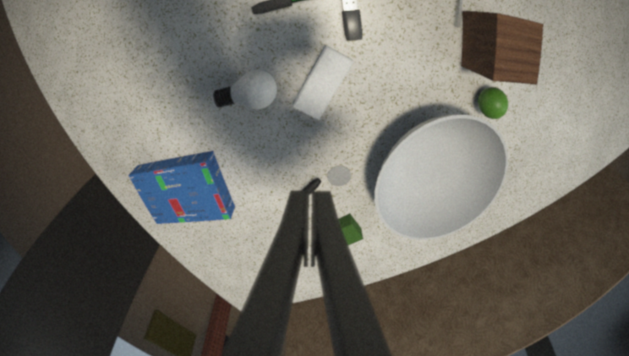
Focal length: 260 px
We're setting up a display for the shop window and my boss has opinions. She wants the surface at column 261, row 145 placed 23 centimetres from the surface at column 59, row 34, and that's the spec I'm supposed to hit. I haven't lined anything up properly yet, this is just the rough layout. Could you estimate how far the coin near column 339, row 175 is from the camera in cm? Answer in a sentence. It's about 27.4 centimetres away.
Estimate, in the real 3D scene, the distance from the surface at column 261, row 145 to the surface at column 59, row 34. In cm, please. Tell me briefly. Roughly 28.9 centimetres in a straight line.
